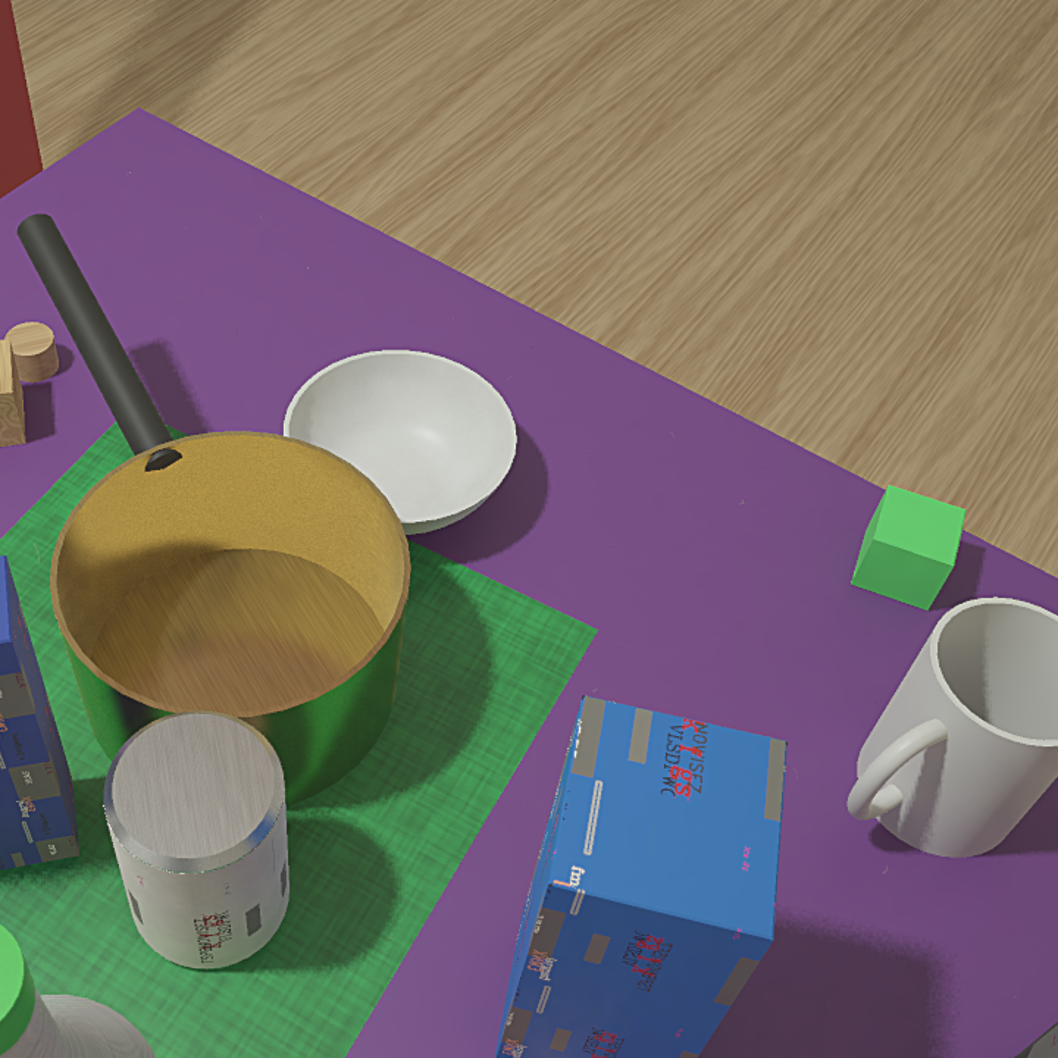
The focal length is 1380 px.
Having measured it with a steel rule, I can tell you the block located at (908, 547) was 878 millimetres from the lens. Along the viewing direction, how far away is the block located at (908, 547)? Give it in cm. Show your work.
Distance from the camera ≈ 87.8 cm, as given
So the depth is 87.8 cm.
